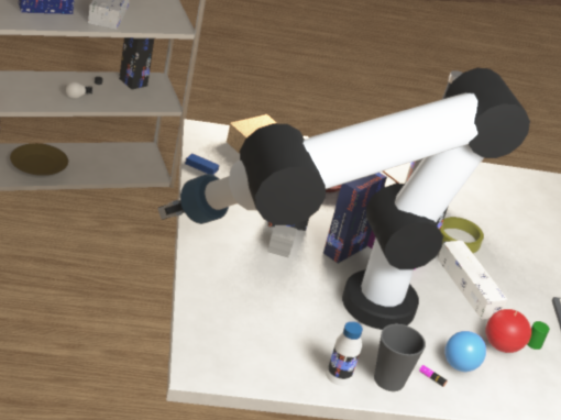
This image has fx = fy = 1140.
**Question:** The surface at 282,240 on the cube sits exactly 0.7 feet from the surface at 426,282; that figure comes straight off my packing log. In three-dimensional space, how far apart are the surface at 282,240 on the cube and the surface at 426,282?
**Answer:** The 3D distance between the surface at 282,240 on the cube and the surface at 426,282 comes to 0.7 feet.

